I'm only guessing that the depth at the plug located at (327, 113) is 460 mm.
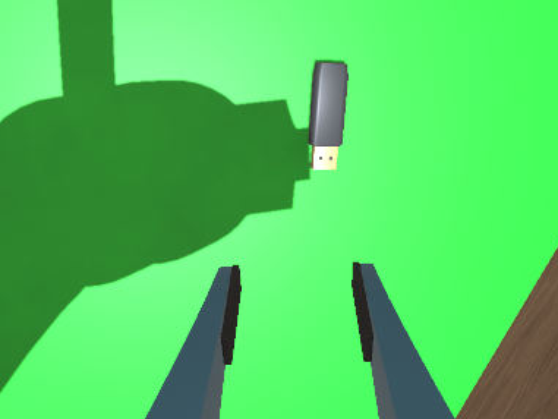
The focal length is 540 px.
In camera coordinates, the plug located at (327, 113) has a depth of 253 mm.
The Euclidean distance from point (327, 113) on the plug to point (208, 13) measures 69 mm.
